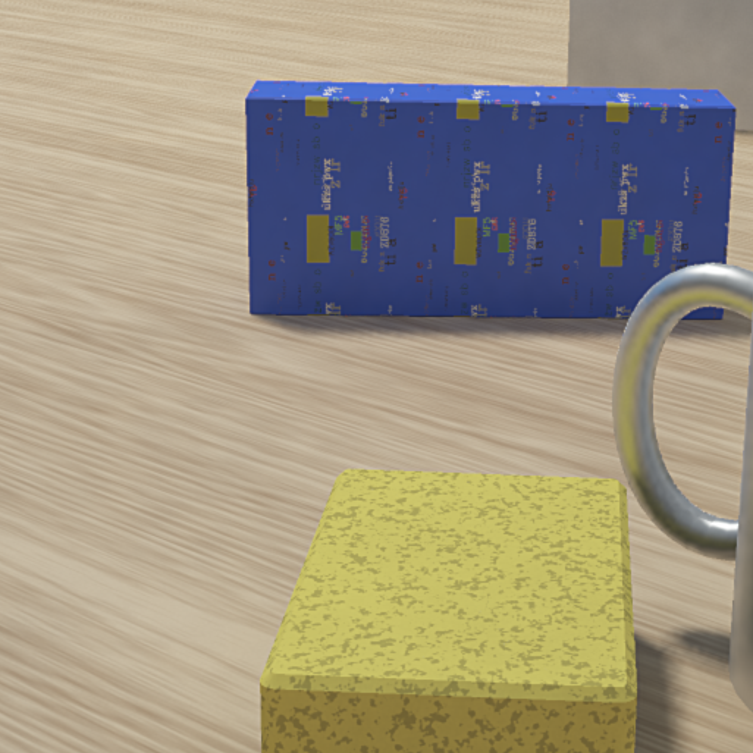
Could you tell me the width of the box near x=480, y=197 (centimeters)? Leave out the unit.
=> 8.7
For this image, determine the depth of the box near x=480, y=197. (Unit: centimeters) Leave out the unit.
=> 65.2
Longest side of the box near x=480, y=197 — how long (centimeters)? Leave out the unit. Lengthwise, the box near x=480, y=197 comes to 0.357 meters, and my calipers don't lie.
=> 35.7
